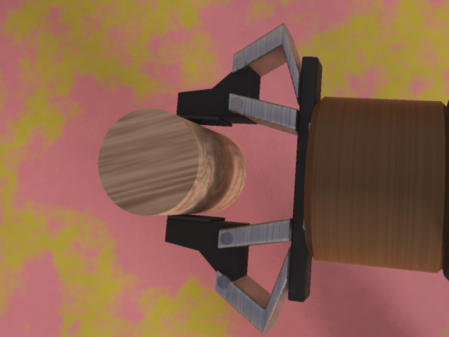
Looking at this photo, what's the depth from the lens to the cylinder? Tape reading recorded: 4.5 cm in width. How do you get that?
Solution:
Actual size = 4.5 cm (given)
Edge pixels: (172, 113), (172, 214)
Size in the image = 214 - 113 = 101 px
Focal length: about 660 px
Distance from the camera = focal length * actual size / size in the image = 660 * 4.5 / 101 = 29.4 cm
